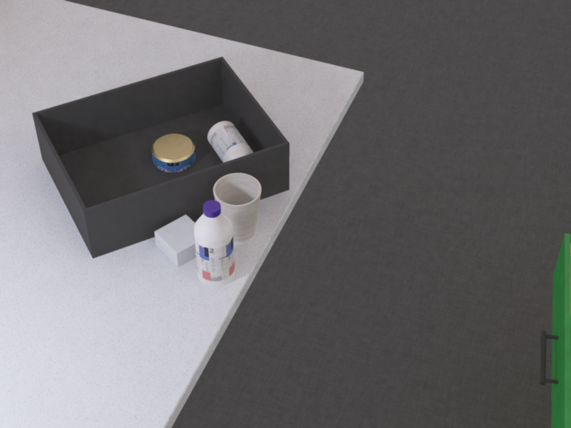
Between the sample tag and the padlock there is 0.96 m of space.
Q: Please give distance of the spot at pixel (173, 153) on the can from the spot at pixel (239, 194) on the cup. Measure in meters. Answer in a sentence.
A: The 3D distance between the spot at pixel (173, 153) on the can and the spot at pixel (239, 194) on the cup comes to 0.19 m.
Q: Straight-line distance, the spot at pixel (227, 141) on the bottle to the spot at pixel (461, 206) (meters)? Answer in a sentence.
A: Taking depth into account, the spot at pixel (227, 141) on the bottle and the spot at pixel (461, 206) are 1.15 m apart.
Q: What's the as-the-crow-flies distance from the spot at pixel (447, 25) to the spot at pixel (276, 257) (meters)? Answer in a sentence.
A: Measured in 3D, the distance from the spot at pixel (447, 25) to the spot at pixel (276, 257) is 1.24 m.
